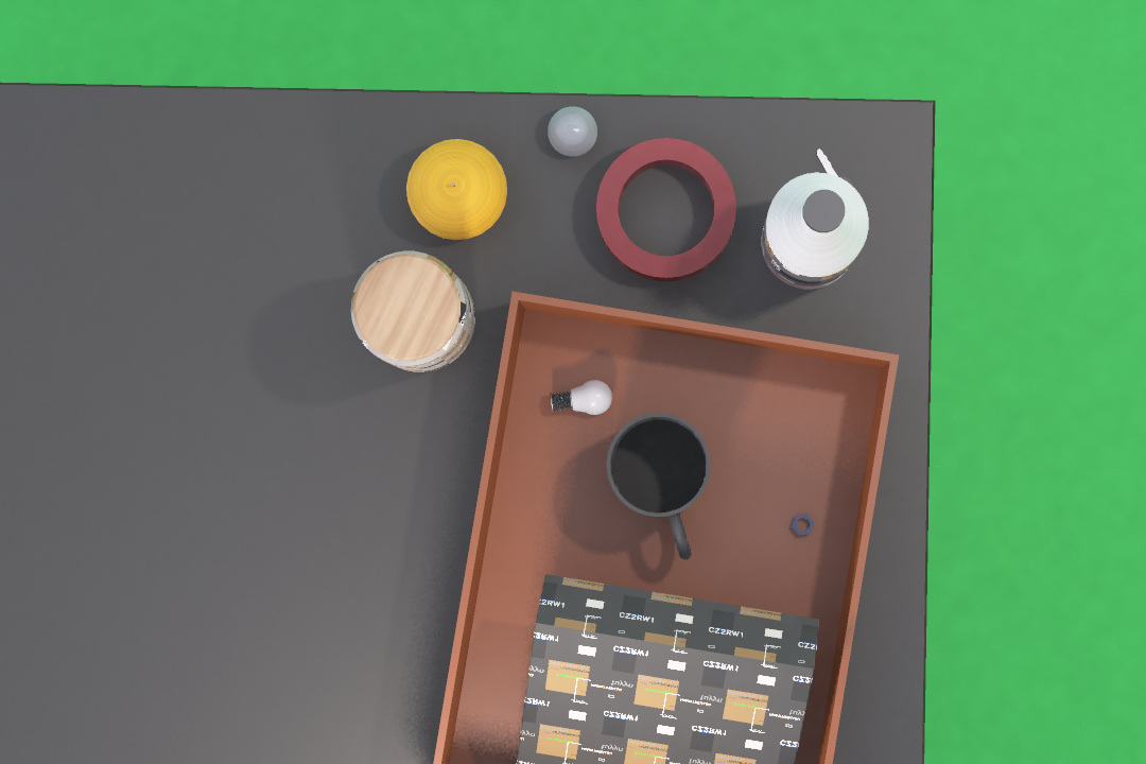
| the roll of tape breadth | 0.4 ft |
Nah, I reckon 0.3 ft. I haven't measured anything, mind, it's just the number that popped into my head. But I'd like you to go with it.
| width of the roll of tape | 0.4 ft |
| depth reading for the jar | 8.7 ft |
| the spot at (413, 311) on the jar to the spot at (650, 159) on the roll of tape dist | 0.8 ft |
